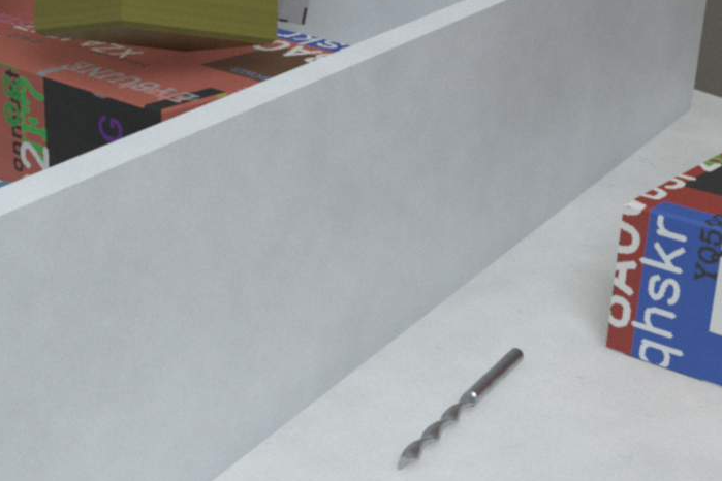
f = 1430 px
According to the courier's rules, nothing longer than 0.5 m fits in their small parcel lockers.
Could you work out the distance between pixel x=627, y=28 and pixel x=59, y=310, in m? 0.277 m
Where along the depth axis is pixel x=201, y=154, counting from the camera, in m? 0.257 m
